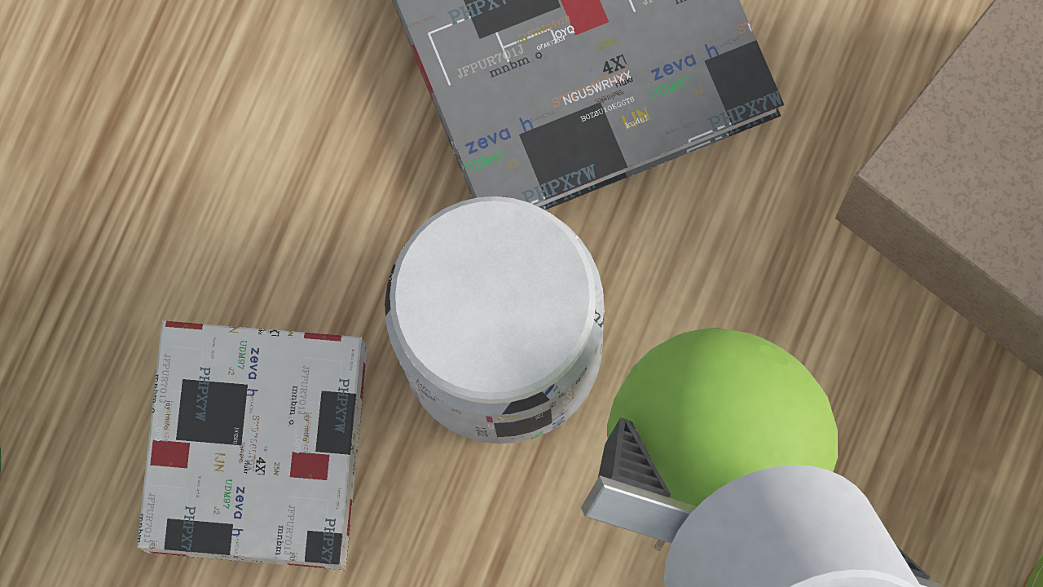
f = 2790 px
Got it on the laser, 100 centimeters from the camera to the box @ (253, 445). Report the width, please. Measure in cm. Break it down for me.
Distance from the camera ≈ 100.0 cm, as given
Edges: (149, 434), (356, 455)
Apparent span = √((356 - 149)² + (455 - 434)²) = 208 px
Actual span = distance from the camera · apparent span / focal length = 100.0 · 208 / 2790 = 7.5 cm
